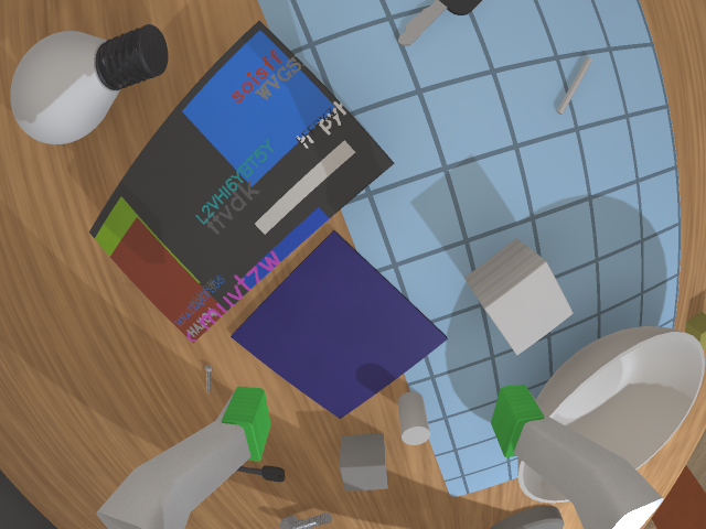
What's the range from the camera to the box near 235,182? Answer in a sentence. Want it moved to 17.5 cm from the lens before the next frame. The box near 235,182 sits 14.1 cm from the camera.
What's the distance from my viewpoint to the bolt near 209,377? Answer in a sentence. The bolt near 209,377 has a depth from the camera of 21 cm.
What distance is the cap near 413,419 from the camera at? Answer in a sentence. The range from the camera to the cap near 413,419 is 18.9 cm.
